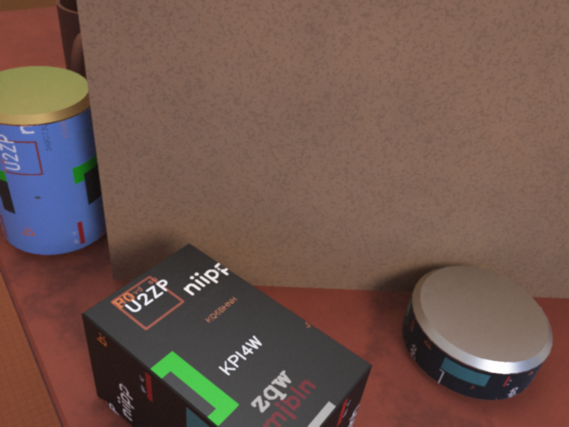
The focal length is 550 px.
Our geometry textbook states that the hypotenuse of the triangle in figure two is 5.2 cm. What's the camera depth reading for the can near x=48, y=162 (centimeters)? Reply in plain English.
The can near x=48, y=162 has a depth from the camera of 33.2 cm.
